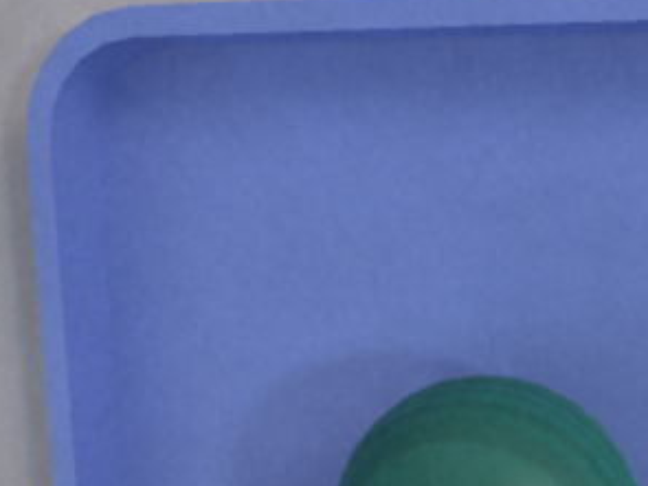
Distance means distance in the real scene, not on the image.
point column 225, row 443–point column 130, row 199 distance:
59 mm
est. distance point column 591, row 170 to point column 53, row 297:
115 mm
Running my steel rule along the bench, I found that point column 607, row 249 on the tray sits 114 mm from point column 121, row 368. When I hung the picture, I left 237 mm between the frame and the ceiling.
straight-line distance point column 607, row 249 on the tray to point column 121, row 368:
114 mm
